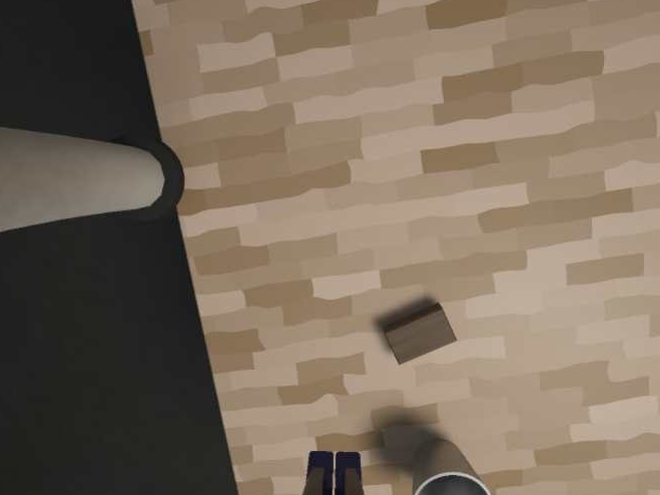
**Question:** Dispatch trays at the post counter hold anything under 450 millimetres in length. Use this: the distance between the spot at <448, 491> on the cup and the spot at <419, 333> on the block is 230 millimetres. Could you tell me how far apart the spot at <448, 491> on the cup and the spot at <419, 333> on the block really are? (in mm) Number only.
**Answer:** 230

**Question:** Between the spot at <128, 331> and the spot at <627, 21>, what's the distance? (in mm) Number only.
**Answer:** 1542

